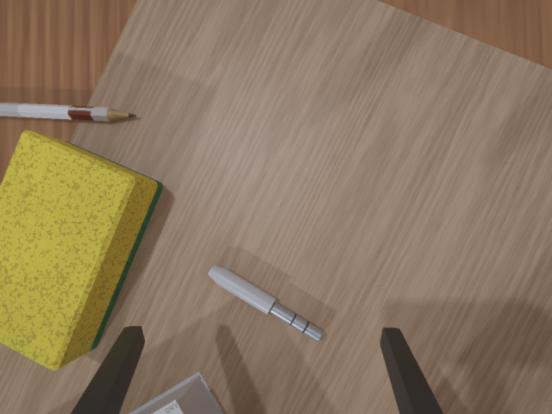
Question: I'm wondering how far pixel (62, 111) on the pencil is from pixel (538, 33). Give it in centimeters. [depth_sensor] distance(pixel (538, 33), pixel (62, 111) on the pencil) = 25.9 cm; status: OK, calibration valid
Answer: 25.9 cm

